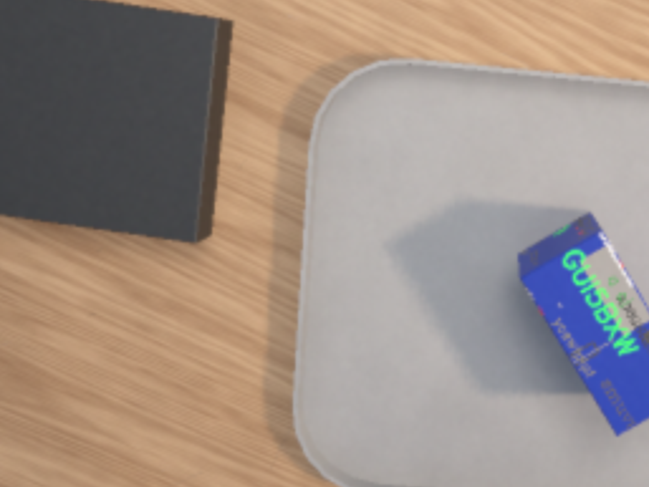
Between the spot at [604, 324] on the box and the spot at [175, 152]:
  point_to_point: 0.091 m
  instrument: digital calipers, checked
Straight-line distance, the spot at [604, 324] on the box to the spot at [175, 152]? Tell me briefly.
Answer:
According to the information above, 0.091 m.
